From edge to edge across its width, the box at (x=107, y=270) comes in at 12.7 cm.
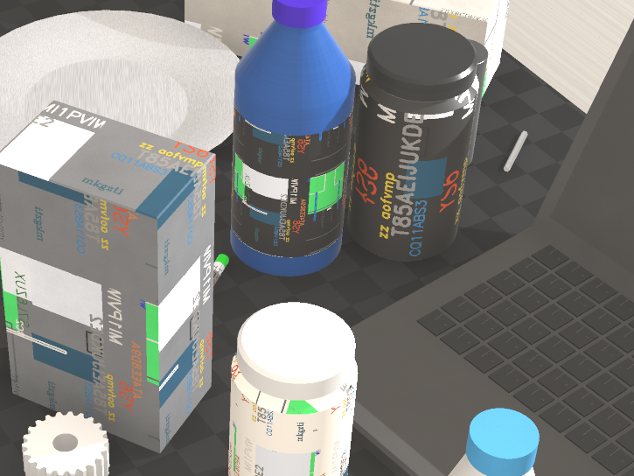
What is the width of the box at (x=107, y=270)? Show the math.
Actual span ~ 12.7 cm, as given
There's nothing to calculate: the width is 12.7 cm.
